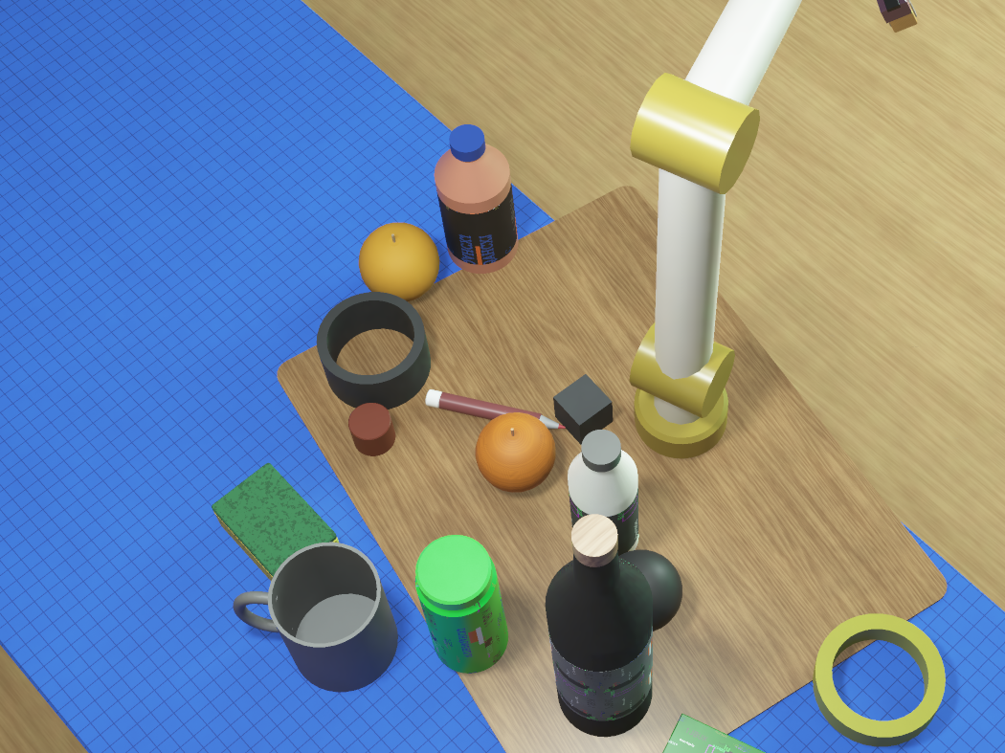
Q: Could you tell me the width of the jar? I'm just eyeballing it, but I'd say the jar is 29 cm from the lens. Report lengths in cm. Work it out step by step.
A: Depth ~ 124.8 cm
Edges: (424, 613), (500, 594)
Size in pixels = sqrt((500 - 424)**2 + (613 - 594)**2) = 78 px
Focal length ~ 1680 px
Physical size = depth * size in pixels / focal length = 124.8 * 78 / 1680 = 5.8 cm
